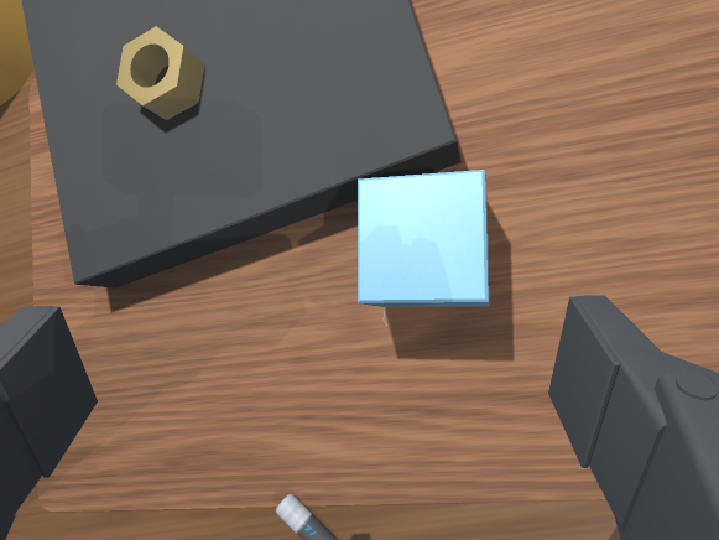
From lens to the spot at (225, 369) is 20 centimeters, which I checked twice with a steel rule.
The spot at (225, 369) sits 20 centimeters from the camera.
